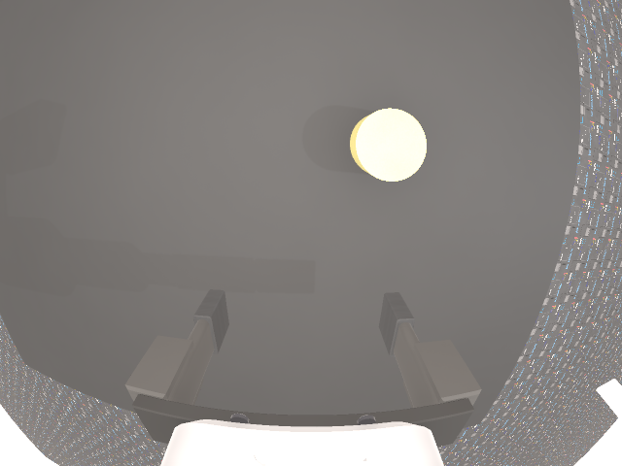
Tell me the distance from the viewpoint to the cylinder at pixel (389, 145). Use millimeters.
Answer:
approx. 129 millimeters
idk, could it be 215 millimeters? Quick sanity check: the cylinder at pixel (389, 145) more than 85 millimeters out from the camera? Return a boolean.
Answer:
true
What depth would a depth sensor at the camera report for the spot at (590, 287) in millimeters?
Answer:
approx. 911 millimeters
